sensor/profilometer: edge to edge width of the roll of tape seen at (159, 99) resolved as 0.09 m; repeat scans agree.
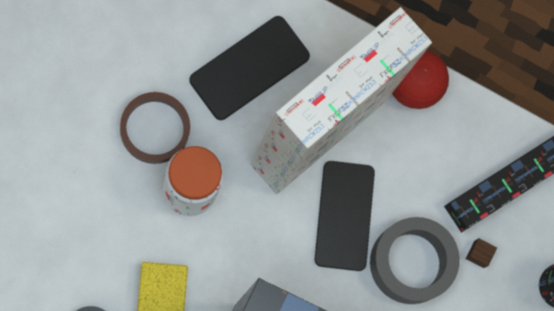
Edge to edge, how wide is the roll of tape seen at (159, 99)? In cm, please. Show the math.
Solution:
Actual size = 9.0 cm (your figure)
No estimate is needed, so the answer is 9.0 cm.
